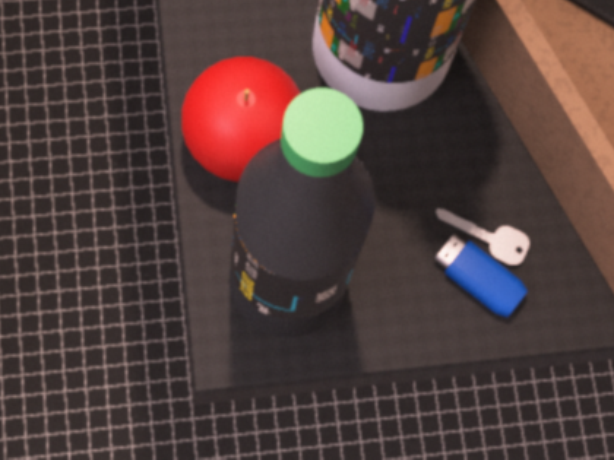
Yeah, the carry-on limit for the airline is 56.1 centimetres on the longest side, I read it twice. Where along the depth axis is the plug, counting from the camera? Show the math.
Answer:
True span ≈ 4.6 cm
Edge pixels: (445, 247), (516, 303)
Span in pixels = sqrt((516 - 445)^2 + (303 - 247)^2) = 90 px
Focal length ≈ 1580 px
Distance from the camera = focal length * true span / span in pixels = 1580 * 4.6 / 90 = 80.8 cm
